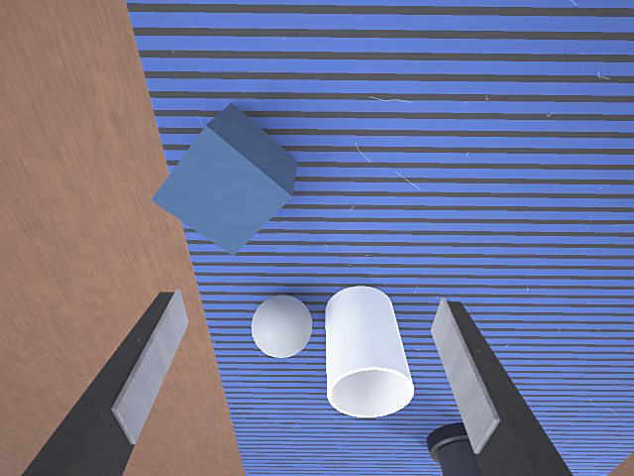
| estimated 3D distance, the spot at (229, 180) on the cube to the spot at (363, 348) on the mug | 0.162 meters |
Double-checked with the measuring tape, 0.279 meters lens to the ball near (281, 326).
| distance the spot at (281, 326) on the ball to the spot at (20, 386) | 2.401 meters |
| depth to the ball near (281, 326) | 0.279 meters |
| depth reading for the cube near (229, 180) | 0.192 meters |
